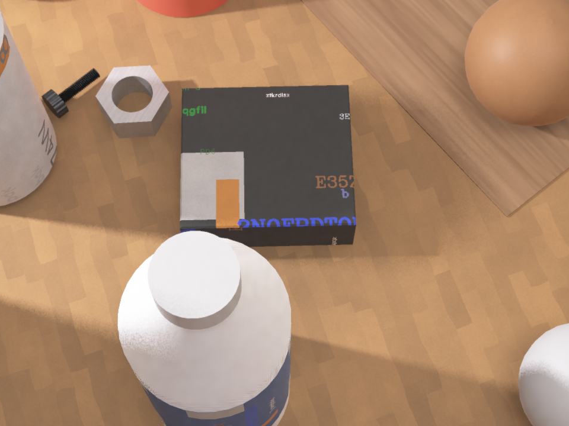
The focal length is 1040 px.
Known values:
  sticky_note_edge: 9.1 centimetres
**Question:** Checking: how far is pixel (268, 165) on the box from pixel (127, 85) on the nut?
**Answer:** 9.3 centimetres.

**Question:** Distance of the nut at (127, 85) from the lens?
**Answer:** 53.6 centimetres.

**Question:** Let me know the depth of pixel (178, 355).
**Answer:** 35.7 centimetres.

